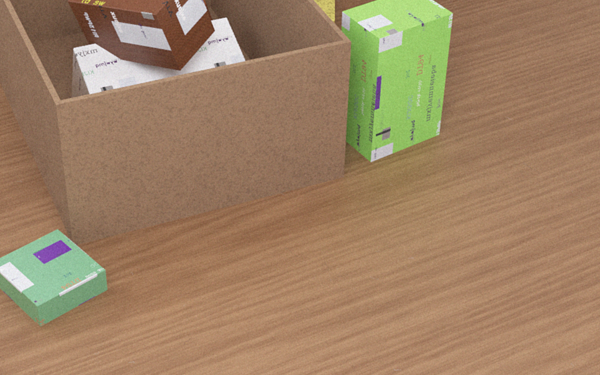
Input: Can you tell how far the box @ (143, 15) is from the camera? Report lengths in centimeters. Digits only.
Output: 121.3
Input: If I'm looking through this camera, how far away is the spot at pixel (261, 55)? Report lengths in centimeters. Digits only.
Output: 145.3
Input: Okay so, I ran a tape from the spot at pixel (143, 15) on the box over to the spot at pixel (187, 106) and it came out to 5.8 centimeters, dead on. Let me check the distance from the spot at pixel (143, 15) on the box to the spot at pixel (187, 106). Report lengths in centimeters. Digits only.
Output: 5.8
